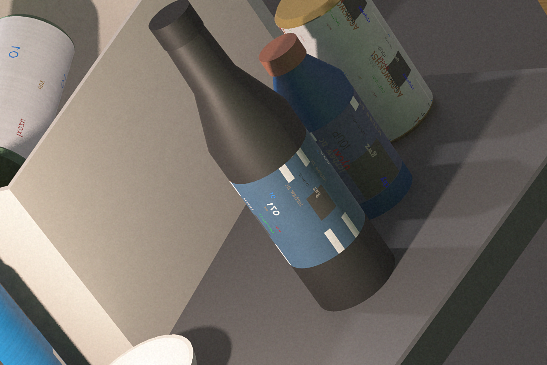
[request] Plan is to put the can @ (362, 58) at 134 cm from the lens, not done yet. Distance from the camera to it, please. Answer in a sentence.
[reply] The camera sees the can @ (362, 58) at a depth of 152 cm.
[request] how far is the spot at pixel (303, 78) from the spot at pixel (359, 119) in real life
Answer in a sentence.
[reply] Taking depth into account, the spot at pixel (359, 119) and the spot at pixel (303, 78) are 5 cm apart.
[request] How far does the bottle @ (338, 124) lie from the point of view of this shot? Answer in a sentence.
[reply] Seen from the camera, the bottle @ (338, 124) lies at a depth of 145 cm.
